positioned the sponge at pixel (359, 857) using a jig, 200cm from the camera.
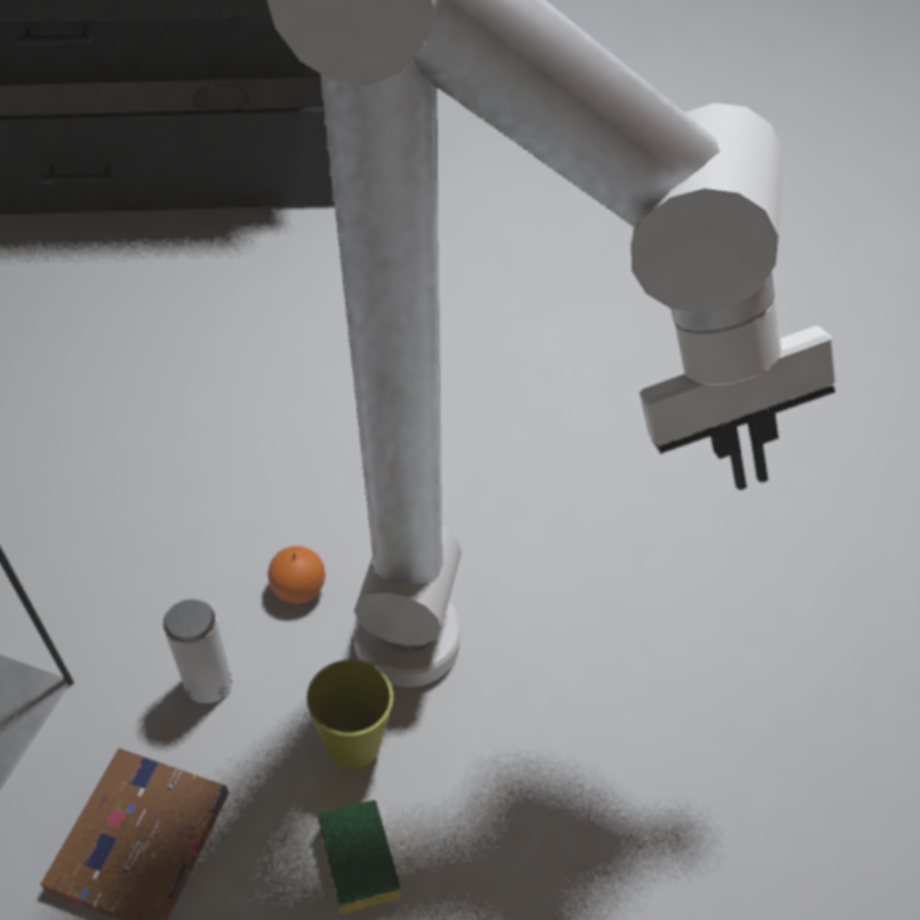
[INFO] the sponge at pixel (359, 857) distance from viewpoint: 200cm
